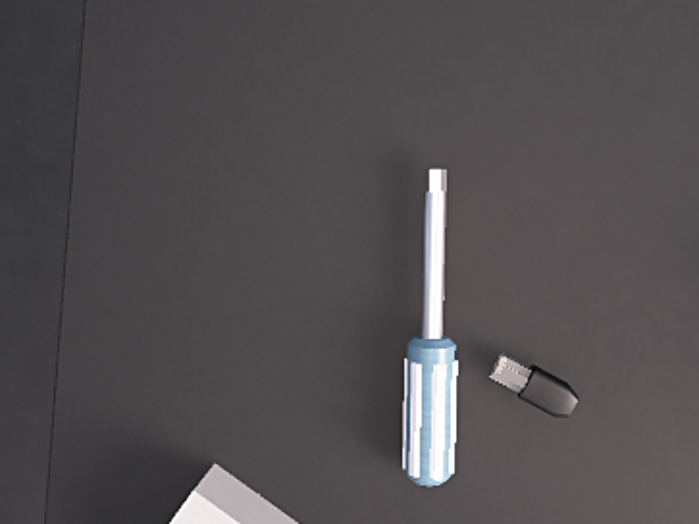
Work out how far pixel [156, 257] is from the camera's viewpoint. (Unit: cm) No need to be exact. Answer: 39
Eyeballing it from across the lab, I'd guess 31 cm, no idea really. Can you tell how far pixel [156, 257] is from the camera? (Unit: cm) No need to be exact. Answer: 39
